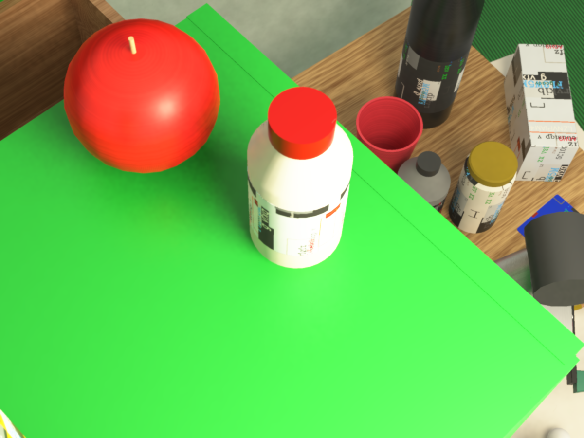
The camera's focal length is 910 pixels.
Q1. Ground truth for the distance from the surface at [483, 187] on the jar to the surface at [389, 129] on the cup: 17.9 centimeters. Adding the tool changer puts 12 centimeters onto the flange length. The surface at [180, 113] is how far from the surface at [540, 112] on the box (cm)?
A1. 87.9 centimeters

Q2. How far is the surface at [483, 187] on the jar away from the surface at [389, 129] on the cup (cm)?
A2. 17.9 centimeters

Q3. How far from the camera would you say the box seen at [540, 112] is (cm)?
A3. 123.2 centimeters

